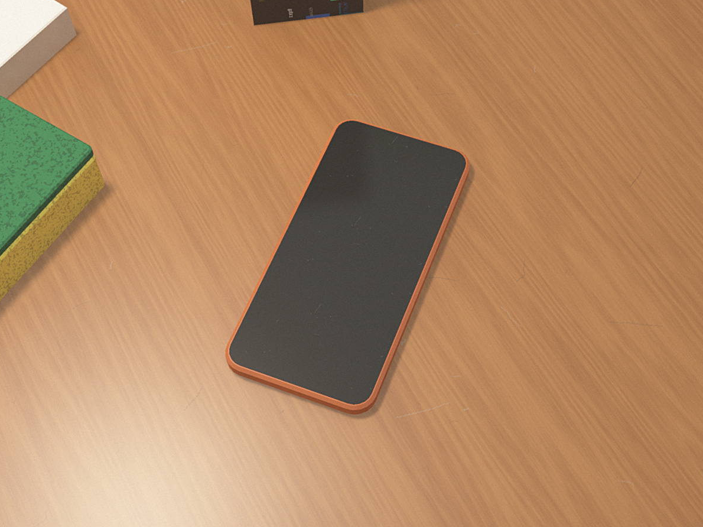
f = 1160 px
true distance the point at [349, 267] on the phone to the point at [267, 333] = 52 mm
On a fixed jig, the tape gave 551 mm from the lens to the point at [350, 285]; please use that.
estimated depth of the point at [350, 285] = 551 mm
